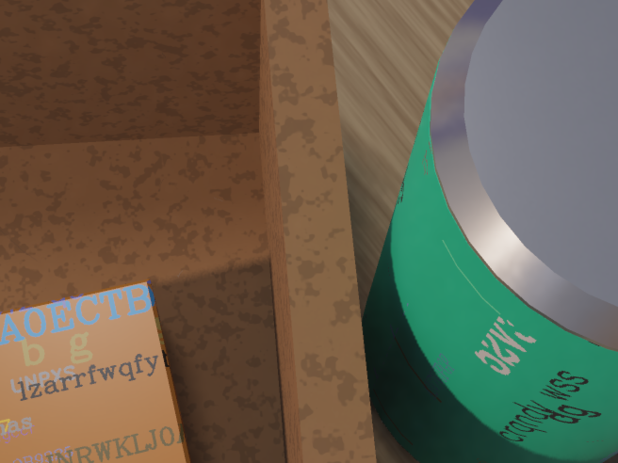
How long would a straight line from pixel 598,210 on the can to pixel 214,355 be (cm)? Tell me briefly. As the crow flies, pixel 598,210 on the can to pixel 214,355 is 13.1 cm.
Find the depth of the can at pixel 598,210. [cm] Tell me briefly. Measured from the camera, the can at pixel 598,210 is 15.3 cm away.
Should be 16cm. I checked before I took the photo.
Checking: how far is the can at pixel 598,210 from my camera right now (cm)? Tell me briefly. The camera sees the can at pixel 598,210 at a depth of 16 cm.
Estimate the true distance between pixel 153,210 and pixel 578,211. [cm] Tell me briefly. The direct distance between pixel 153,210 and pixel 578,211 works out to 15.1 cm.
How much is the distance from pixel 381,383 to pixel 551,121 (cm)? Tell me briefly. The 3D distance between pixel 381,383 and pixel 551,121 comes to 10.5 cm.
